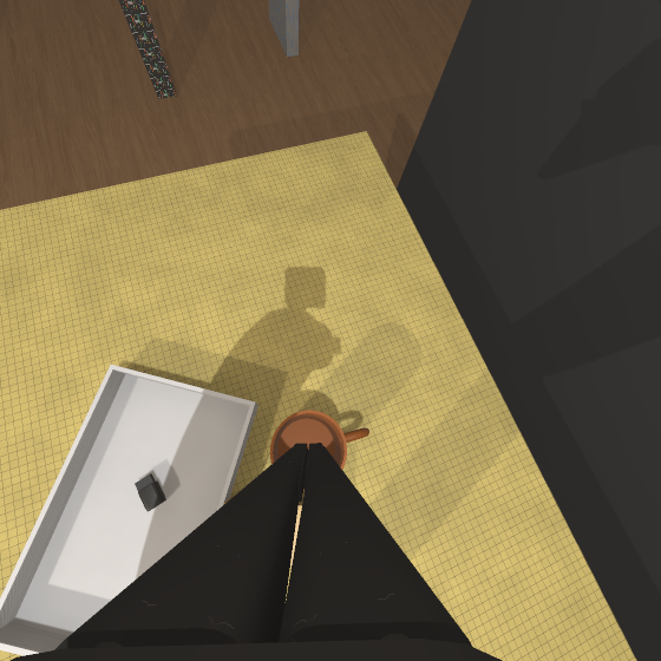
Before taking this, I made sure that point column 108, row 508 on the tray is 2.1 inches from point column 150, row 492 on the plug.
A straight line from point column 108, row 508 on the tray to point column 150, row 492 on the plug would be 2.1 inches long.
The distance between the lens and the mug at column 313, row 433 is 16.4 inches.
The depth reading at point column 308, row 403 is 17 inches.
